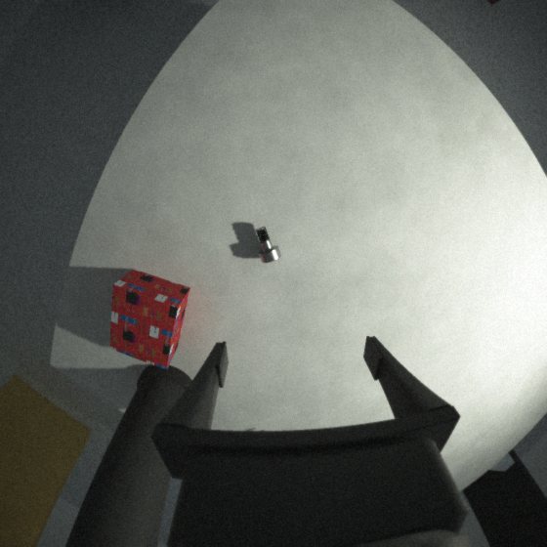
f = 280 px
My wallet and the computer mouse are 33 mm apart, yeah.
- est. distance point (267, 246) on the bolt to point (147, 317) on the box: 149 mm
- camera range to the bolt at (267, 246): 288 mm
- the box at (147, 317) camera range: 271 mm
